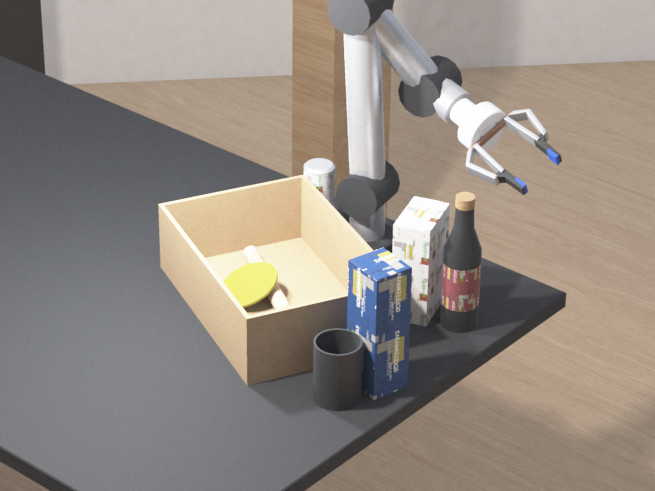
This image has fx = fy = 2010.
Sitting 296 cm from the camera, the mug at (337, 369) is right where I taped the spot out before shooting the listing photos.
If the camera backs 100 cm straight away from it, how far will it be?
Going by the figure you gave, it's 396 cm.

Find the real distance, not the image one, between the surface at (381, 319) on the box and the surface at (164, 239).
I get 50 cm.

